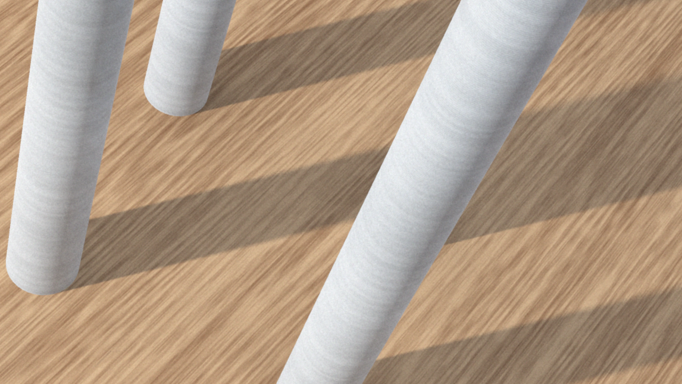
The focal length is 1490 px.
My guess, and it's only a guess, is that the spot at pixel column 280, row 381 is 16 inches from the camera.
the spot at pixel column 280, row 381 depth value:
20 inches.
